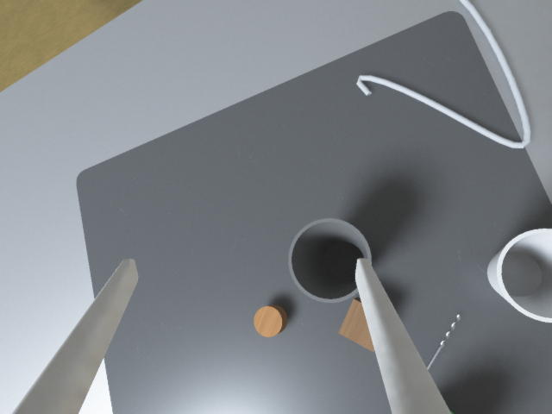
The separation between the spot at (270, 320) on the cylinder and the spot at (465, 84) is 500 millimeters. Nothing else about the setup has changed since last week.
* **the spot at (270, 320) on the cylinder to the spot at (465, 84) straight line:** 500 millimeters.
